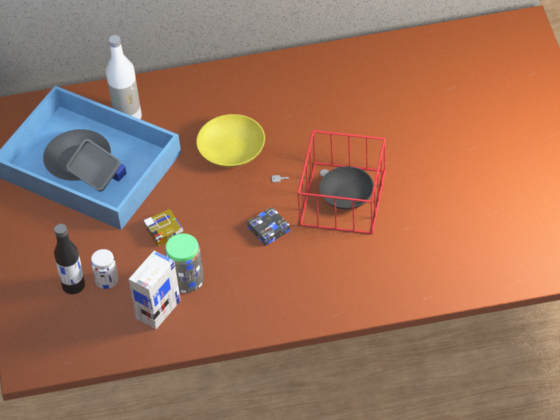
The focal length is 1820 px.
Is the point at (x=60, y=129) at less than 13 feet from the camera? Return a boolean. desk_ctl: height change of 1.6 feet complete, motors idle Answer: False
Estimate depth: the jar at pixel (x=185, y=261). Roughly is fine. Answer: 15 feet
